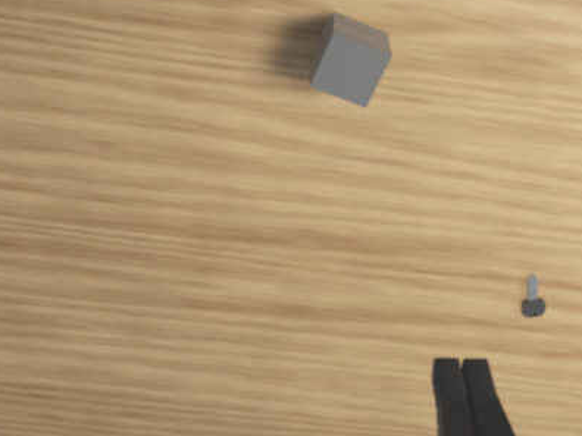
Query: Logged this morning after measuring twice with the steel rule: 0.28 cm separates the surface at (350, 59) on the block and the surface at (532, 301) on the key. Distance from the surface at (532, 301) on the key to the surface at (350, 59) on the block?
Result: I think there's been a mix-up: it looks like 0.28 m, not 0.28 cm.
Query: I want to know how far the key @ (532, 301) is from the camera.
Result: around 0.563 m
